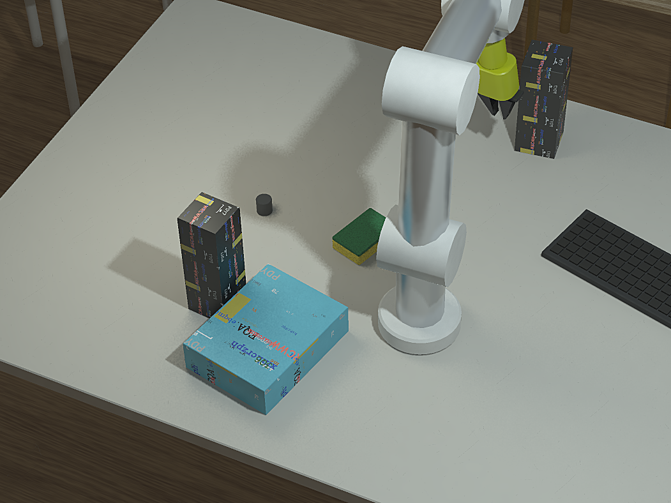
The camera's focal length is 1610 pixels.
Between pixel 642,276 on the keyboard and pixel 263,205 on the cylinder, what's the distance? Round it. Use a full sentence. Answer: Taking depth into account, pixel 642,276 on the keyboard and pixel 263,205 on the cylinder are 0.6 m apart.
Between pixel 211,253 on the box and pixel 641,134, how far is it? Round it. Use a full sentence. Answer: A string stretched from pixel 211,253 on the box to pixel 641,134 would measure 0.9 m.
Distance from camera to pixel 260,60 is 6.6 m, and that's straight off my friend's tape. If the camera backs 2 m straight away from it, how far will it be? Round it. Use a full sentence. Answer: That comes to 8.6 m.
